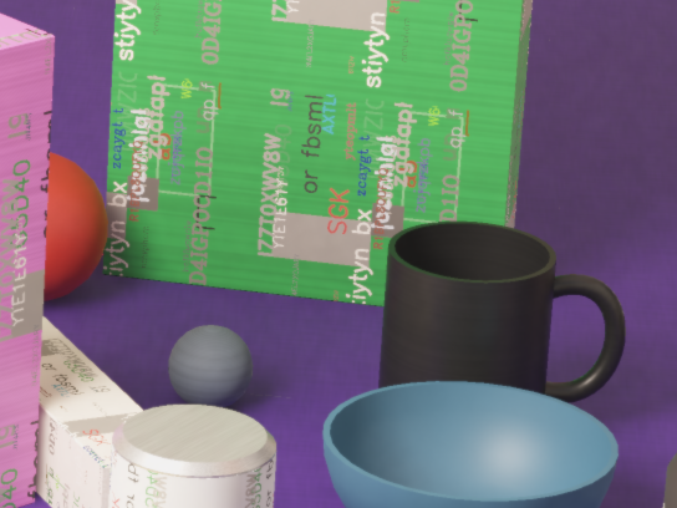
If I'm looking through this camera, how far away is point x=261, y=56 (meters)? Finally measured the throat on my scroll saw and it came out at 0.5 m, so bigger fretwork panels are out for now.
Close to 2.3 m.
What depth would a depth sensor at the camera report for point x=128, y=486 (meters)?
1.86 m.
